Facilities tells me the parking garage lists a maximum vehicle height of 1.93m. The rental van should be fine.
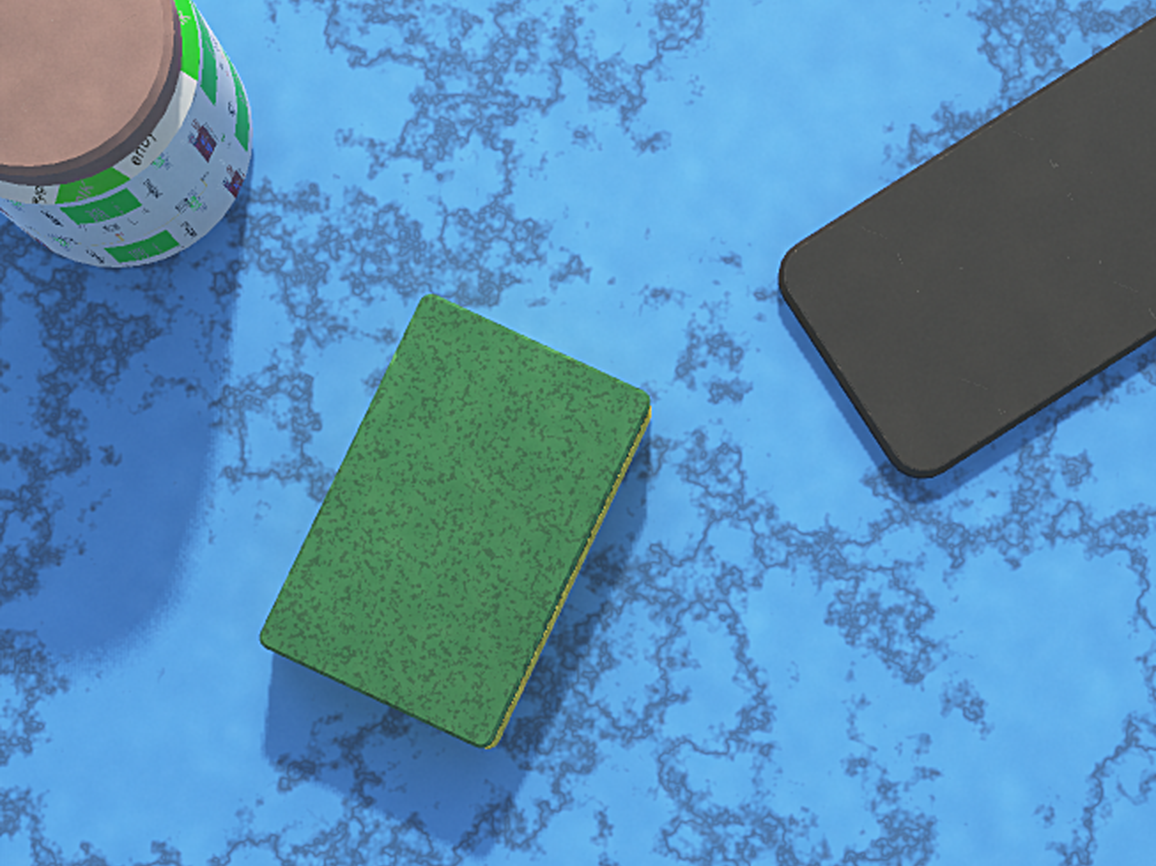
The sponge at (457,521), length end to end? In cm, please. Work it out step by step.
Depth ≈ 69.7 cm
Endpoints: (373, 699), (541, 343)
Apparent size = √((541 − 373)² + (699 − 343)²) = 394 px
Focal length ≈ 2530 px
Physical size = depth × apparent size ÷ focal length = 69.7 × 394 ÷ 2530 = 10.9 cm
